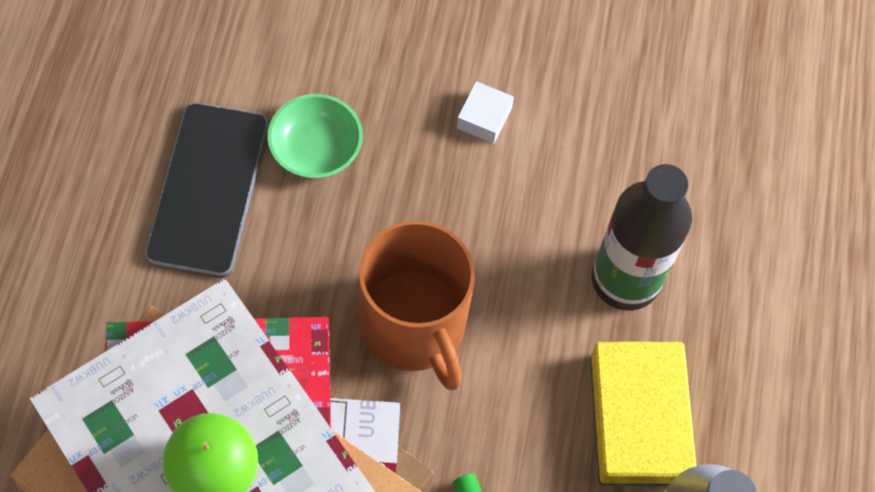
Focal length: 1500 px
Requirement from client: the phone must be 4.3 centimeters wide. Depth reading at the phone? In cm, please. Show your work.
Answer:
Physical size ≈ 7.4 cm
Edge pixels: (164, 179), (249, 200)
Apparent size = √((249 - 164)² + (200 - 179)²) = 88 px
Depth = focal length × physical size / apparent size = 1500 × 7.4 / 88 = 126.1 cm
